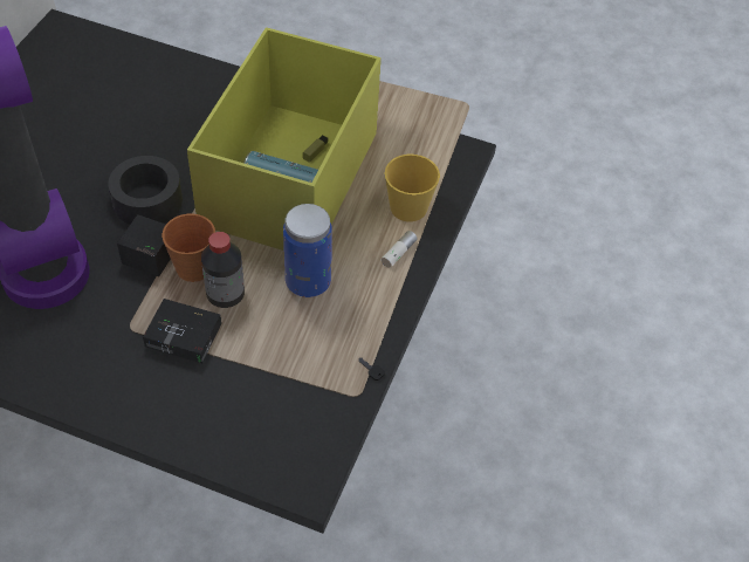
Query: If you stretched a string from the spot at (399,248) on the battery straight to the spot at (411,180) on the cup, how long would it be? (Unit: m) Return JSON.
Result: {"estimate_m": 0.14}
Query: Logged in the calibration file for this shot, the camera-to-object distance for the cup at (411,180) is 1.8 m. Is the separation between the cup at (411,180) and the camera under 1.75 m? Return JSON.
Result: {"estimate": false}
